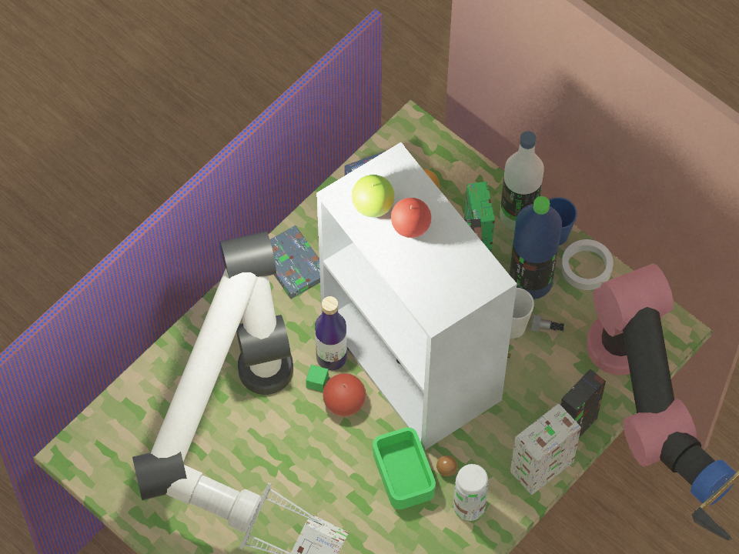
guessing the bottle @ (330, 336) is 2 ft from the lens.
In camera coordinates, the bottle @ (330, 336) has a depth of 14 ft.
